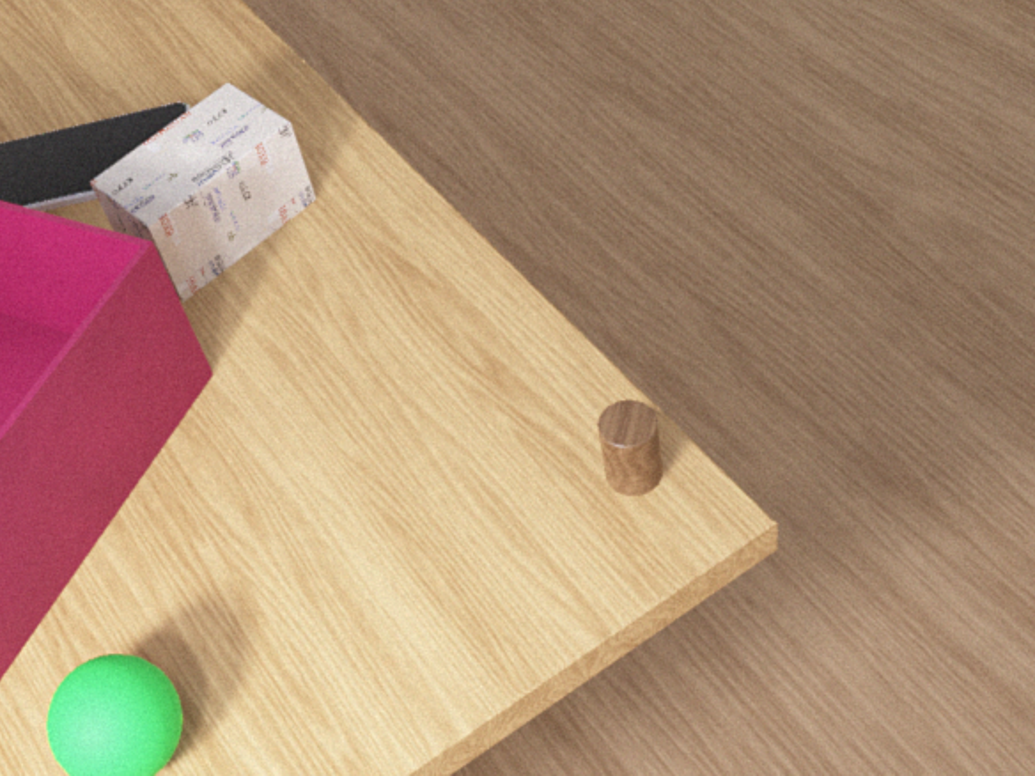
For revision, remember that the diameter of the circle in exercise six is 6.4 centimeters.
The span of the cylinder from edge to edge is 3 centimeters.
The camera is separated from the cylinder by 80 centimeters.
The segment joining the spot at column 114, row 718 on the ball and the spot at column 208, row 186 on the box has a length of 35.6 centimeters.
